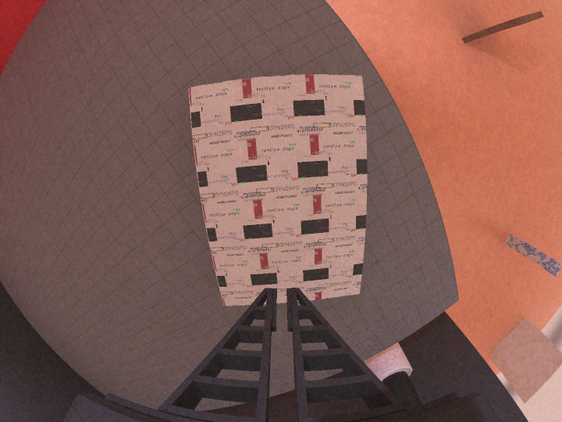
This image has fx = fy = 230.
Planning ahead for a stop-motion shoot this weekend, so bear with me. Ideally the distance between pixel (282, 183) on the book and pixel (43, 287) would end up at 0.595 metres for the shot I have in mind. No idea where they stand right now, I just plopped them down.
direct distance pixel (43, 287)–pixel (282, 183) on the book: 0.545 metres.
